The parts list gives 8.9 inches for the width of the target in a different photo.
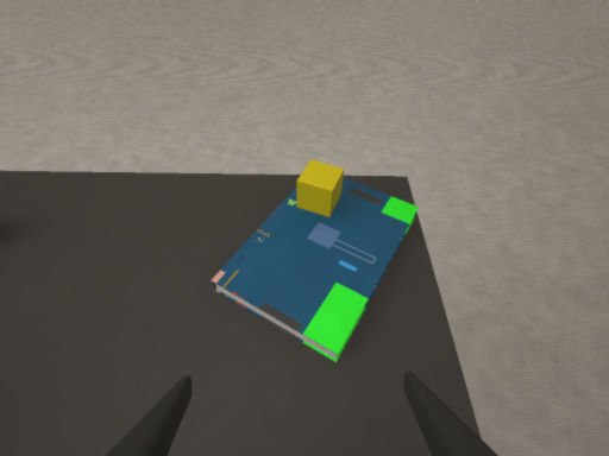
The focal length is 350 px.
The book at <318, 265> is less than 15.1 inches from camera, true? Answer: Yes.
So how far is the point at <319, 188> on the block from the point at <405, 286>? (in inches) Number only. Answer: 4.9
